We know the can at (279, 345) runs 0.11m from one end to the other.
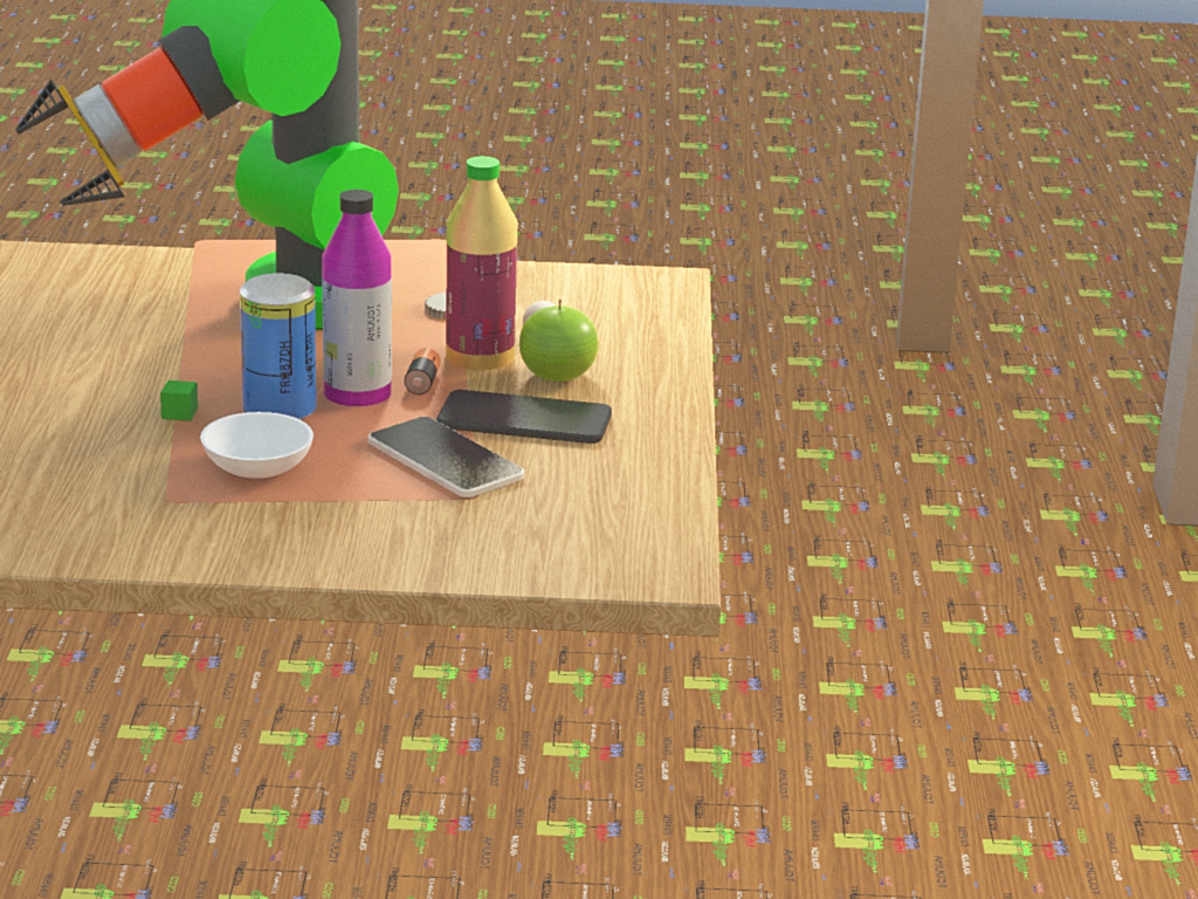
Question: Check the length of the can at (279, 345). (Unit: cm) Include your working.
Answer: Physical span ≈ 11.0 cm (from the question)
No estimate is needed, so the answer is 11.0 cm.
